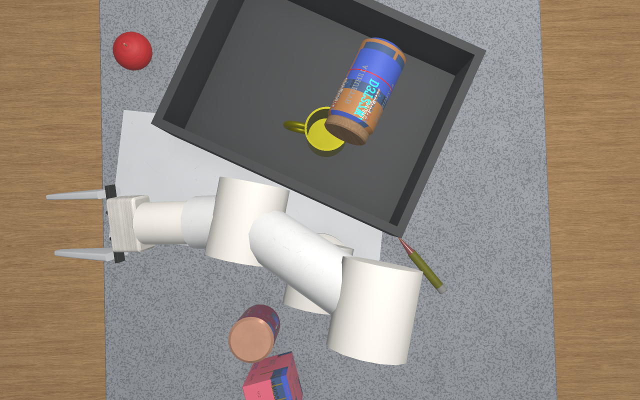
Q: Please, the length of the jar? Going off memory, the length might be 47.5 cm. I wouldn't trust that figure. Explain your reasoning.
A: Distance ≈ 78.3 cm
Edges: (341, 140), (389, 41)
Apparent size = sqrt((389 - 341)^2 + (140 - 41)^2) = 110 px
Focal length ≈ 550 px
True size = distance * apparent size / focal length = 78.3 * 110 / 550 = 15.7 cm
